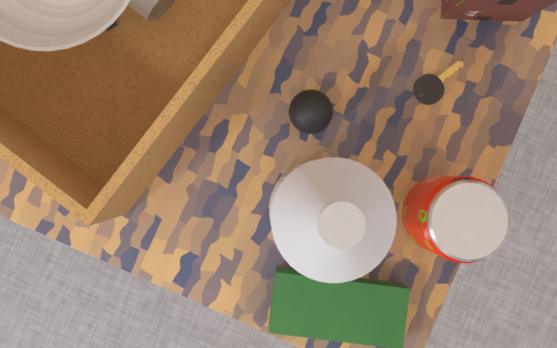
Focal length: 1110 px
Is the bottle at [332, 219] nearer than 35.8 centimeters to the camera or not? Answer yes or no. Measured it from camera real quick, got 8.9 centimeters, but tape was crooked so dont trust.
No

